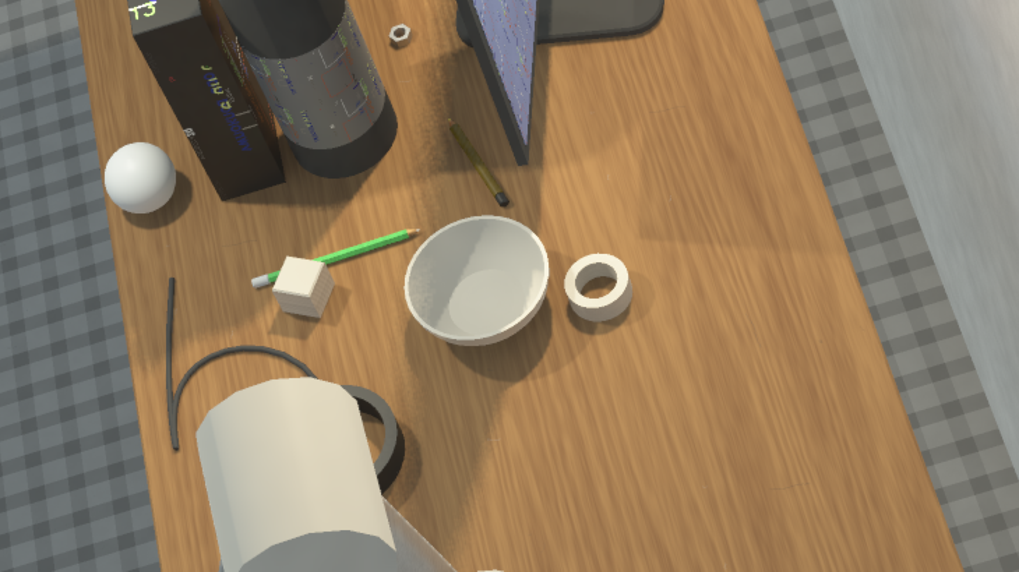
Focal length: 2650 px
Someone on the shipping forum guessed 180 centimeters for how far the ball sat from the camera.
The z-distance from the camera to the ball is 208 centimeters.
